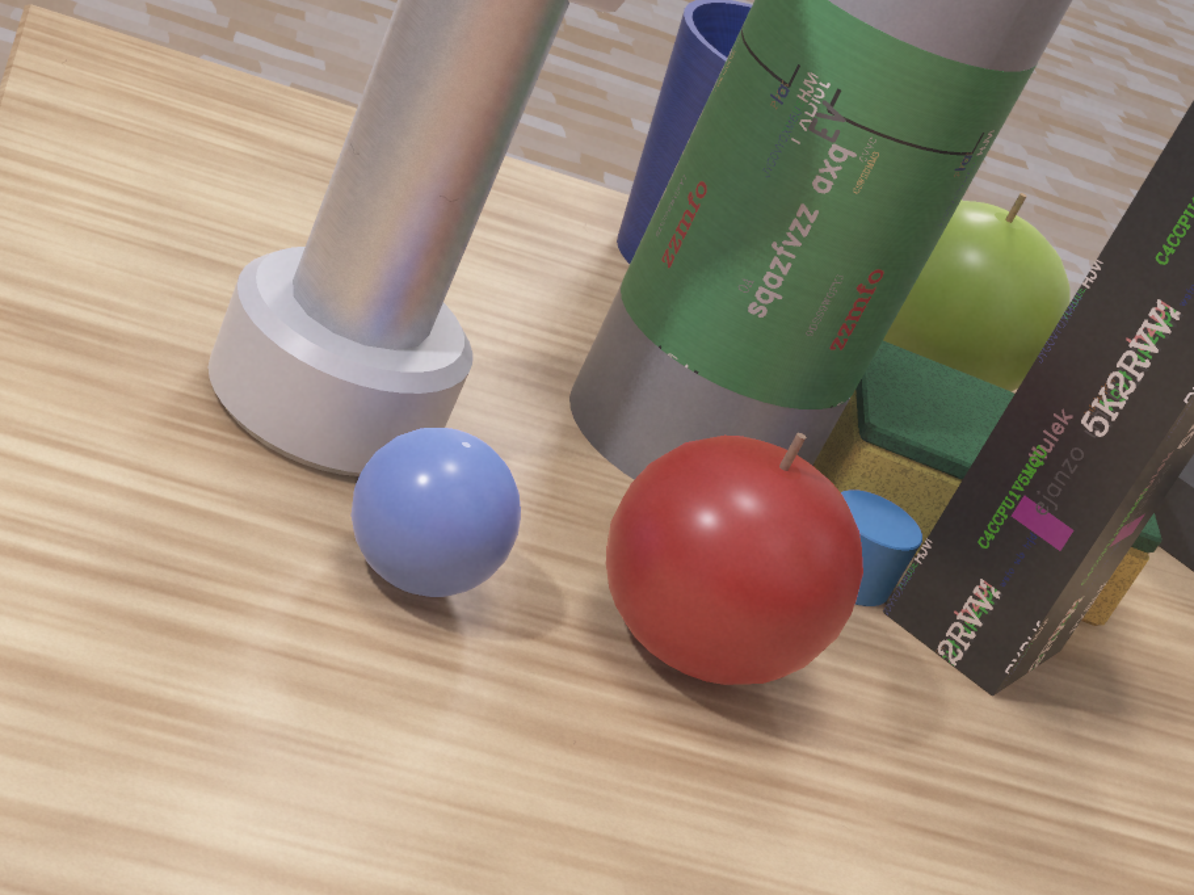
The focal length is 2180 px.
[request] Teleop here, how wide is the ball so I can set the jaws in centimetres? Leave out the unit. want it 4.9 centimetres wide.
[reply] 4.2
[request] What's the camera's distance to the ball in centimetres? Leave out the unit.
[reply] 53
